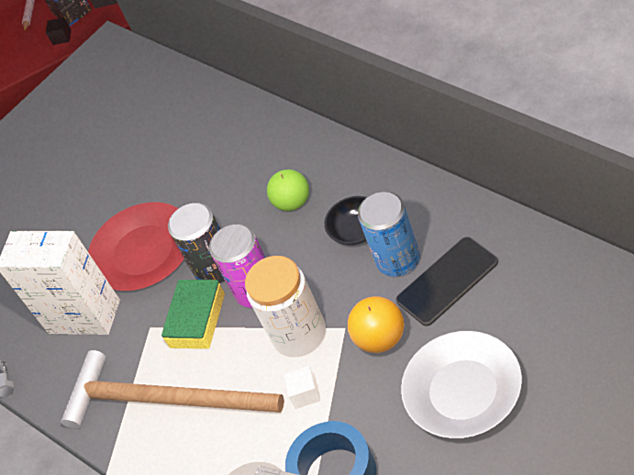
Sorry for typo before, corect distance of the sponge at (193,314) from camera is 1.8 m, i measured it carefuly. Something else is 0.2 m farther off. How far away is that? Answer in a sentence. That would be 2 m.
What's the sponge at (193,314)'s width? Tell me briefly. 0.07 m wide.
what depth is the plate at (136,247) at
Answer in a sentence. The depth is 1.94 m.
